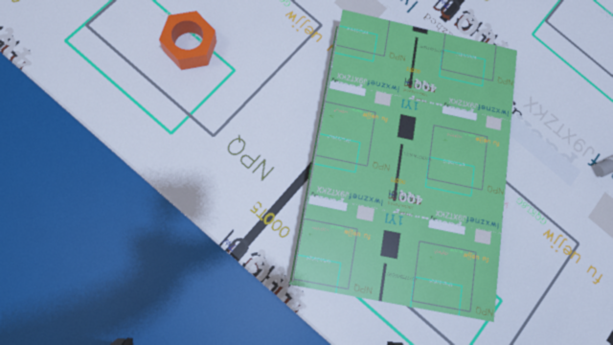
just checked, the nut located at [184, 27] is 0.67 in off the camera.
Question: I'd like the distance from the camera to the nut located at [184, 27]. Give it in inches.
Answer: That 0.67 in doesn't fit this picture. I'd estimate 15.2 in.

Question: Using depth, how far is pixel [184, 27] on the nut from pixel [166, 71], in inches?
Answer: about 1.5 in

